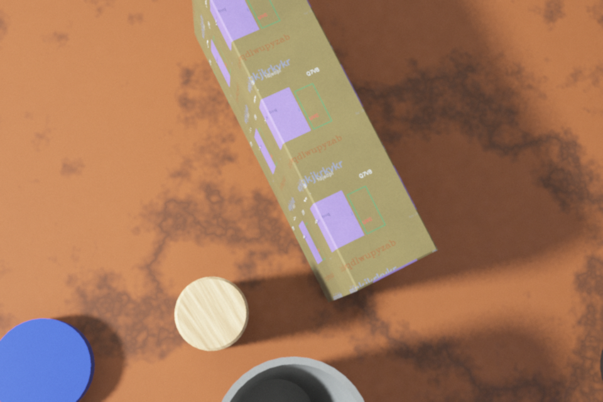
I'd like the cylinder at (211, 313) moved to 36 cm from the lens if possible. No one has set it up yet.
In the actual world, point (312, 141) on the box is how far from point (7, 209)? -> 18.1 cm.
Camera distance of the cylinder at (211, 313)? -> 36.6 cm.
